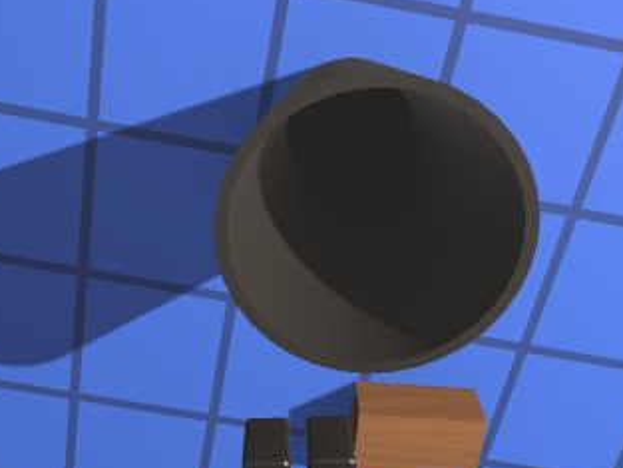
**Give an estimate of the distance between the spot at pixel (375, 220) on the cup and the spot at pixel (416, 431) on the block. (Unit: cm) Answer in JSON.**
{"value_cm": 8.9}

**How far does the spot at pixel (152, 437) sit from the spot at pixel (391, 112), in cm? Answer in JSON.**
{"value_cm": 16.6}

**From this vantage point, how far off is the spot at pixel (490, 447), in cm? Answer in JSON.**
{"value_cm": 28.5}

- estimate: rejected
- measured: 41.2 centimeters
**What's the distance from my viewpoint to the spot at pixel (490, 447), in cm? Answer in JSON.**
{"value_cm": 41.2}

